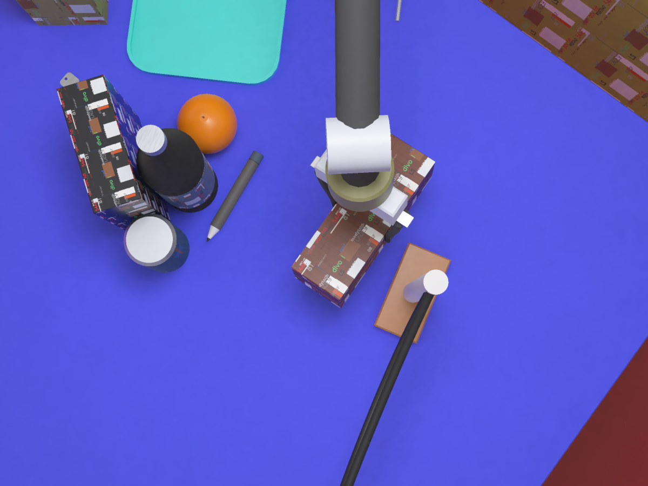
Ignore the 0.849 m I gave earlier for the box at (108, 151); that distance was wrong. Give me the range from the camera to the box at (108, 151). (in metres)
1.049
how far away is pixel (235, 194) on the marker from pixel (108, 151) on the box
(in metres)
0.233
